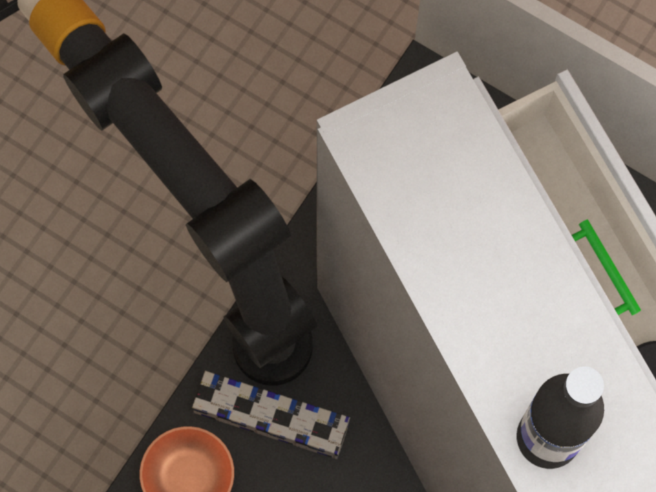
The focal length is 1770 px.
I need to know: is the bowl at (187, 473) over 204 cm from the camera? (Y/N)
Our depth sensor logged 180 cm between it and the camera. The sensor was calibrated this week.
N.
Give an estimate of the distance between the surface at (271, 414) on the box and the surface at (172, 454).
Straight line: 11 cm.
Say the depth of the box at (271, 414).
179 cm from the camera.
